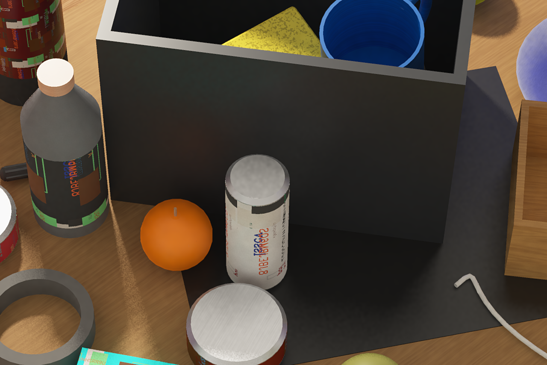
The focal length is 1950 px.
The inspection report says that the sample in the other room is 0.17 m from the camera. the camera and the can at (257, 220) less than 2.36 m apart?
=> yes
